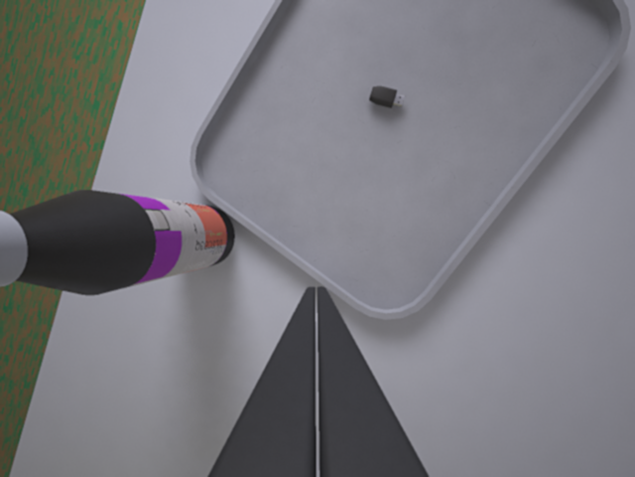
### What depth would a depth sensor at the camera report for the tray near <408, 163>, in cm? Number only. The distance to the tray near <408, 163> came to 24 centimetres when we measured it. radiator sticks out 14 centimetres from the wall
24

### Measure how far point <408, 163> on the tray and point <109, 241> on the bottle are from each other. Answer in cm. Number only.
21.8

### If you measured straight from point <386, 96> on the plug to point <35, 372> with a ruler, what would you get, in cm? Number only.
166

